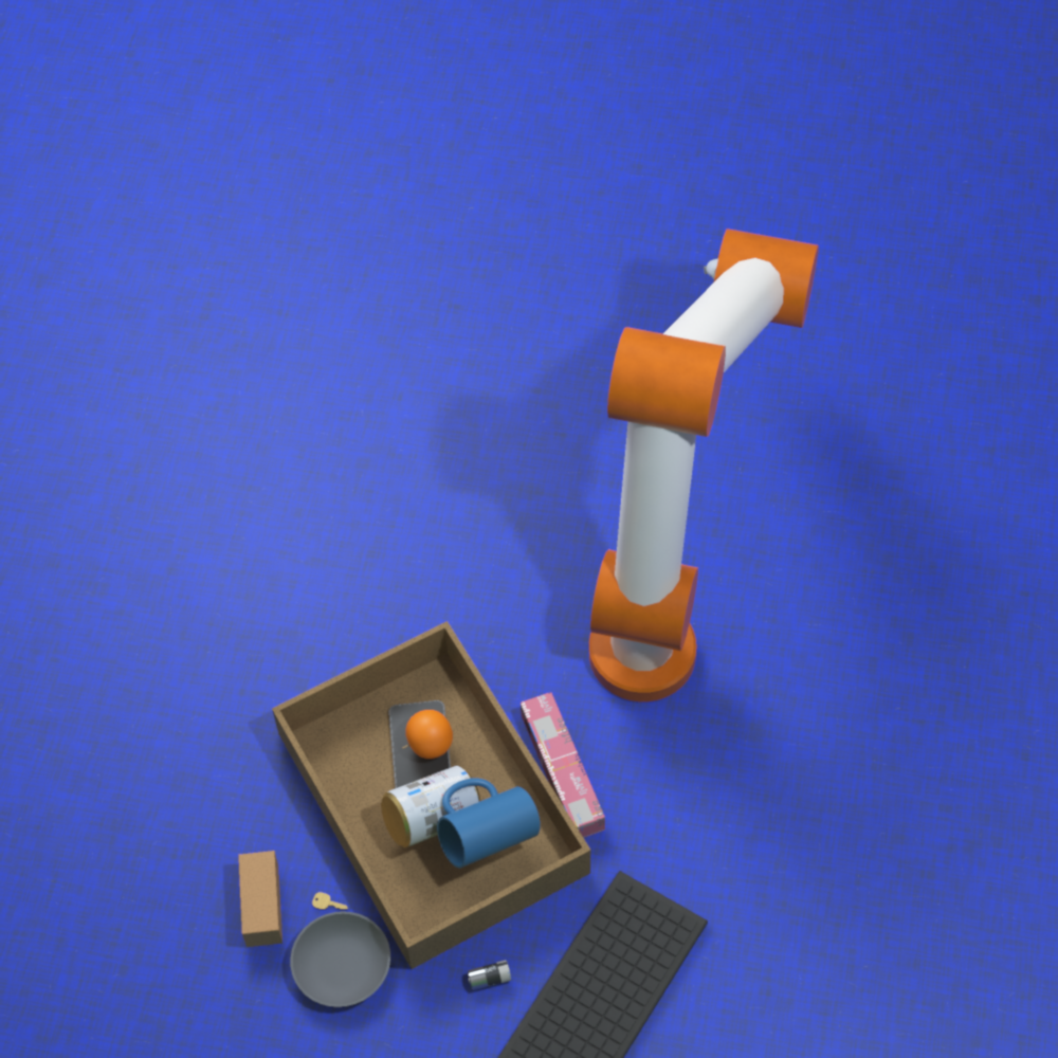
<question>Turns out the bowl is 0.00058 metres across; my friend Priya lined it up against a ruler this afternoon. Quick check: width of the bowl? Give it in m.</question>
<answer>That 0.00058 metres doesn't fit this picture. I'd estimate 0.12 metres.</answer>
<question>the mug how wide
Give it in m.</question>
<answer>0.12 metres</answer>
